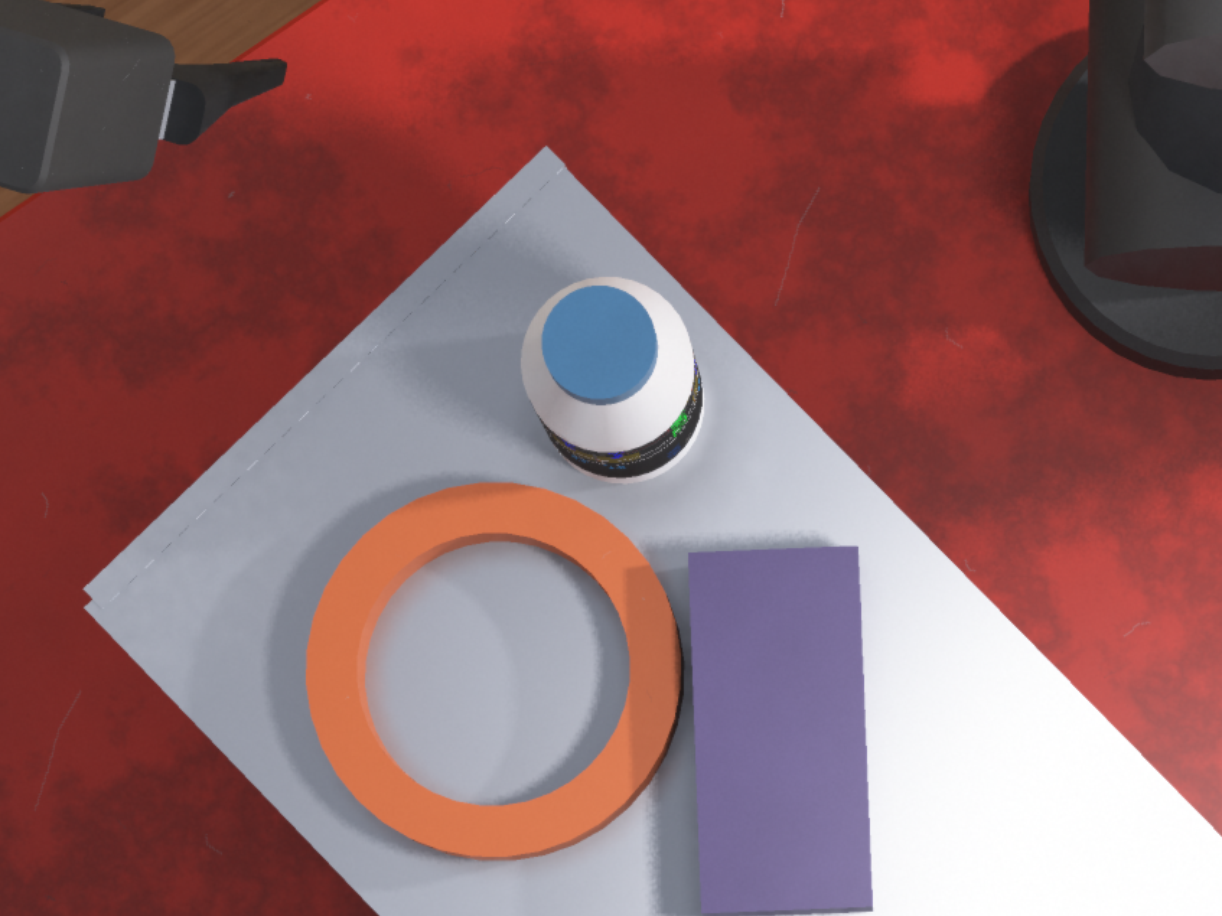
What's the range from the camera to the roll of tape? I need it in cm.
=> ~159 cm.
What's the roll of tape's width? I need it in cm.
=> ~10 cm.
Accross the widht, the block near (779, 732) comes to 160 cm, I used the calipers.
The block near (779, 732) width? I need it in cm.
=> About 5 cm, going by the photo. Is 160 cm a typo?
